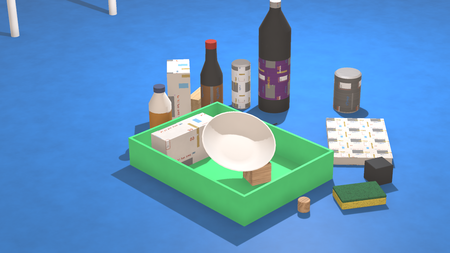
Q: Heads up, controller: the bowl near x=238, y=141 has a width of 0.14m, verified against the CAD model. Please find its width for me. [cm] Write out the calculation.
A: True span = 14.0 cm (as stated)
No estimate is needed, so the answer is 14.0 cm.
